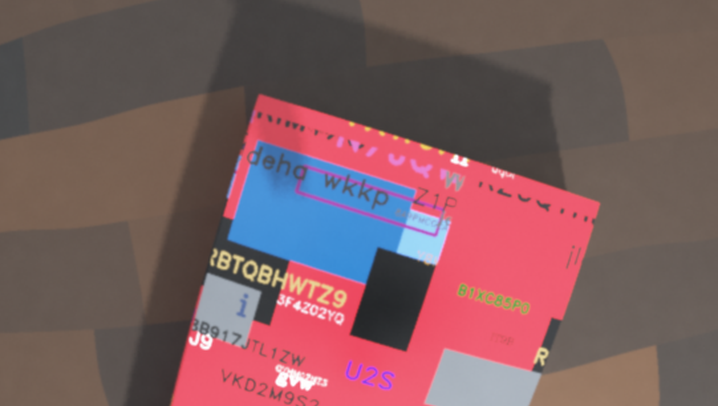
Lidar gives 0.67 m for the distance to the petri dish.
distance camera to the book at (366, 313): 0.186 m
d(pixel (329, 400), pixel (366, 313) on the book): 0.033 m
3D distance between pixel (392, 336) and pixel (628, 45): 0.145 m
